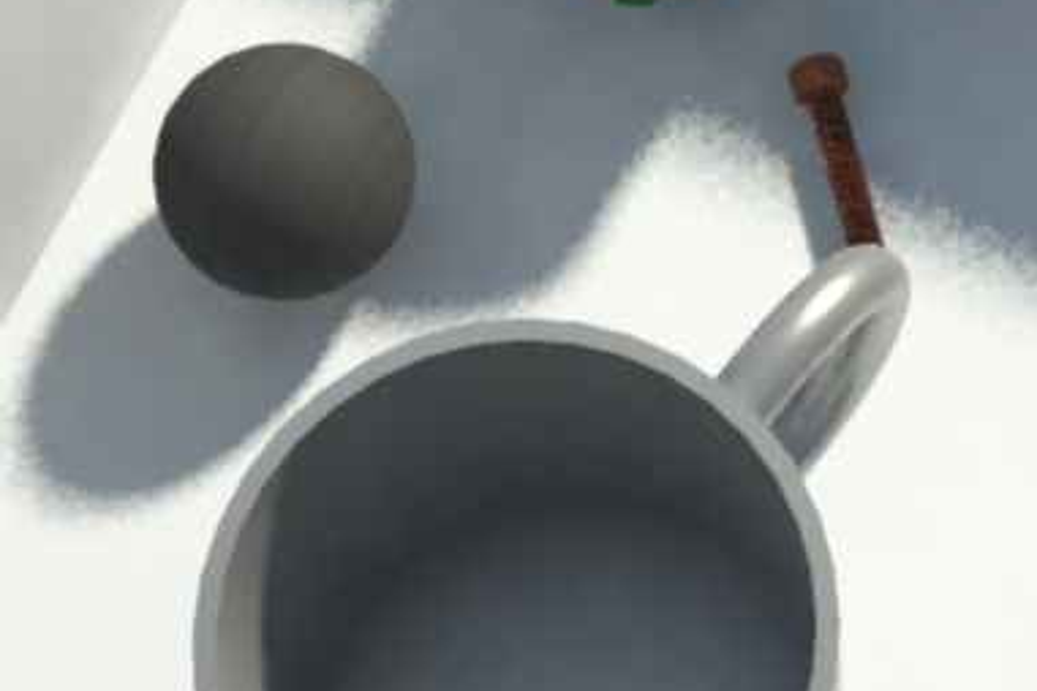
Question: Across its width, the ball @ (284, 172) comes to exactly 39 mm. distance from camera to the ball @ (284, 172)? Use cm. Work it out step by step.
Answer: Actual size ≈ 3.9 cm, as given
Endpoints: (192, 263), (375, 80)
Size in pixels = √((375 − 192)² + (263 − 80)²) = 259 px
Focal length ≈ 3220 px
Depth = focal length × actual size ÷ size in pixels = 3220 × 3.9 ÷ 259 = 48.5 cm
